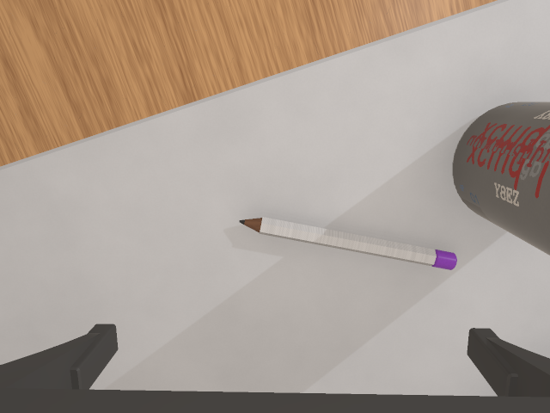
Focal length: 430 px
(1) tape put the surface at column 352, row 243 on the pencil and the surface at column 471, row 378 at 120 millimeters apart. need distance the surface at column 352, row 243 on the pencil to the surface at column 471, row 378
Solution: 120 millimeters.
